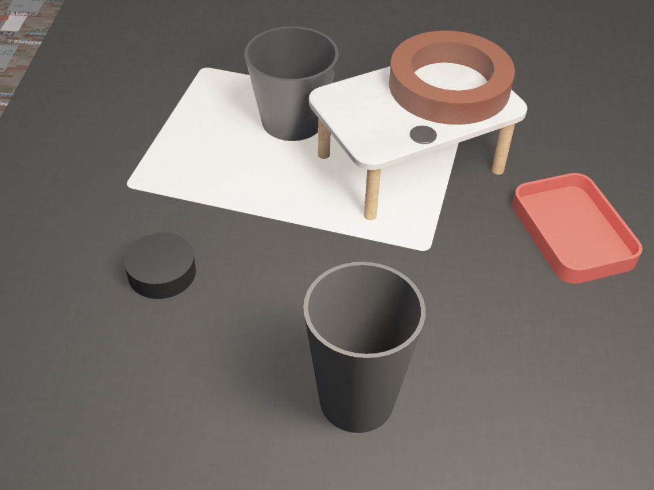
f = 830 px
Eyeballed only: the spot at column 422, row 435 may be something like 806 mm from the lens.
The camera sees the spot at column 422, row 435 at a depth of 619 mm.
